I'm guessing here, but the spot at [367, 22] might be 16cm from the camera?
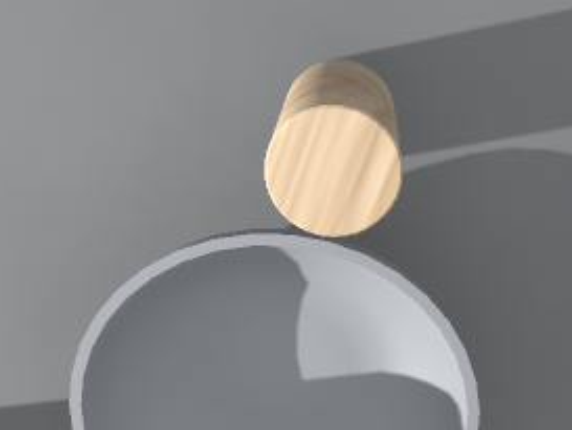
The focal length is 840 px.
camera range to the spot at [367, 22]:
20.9cm
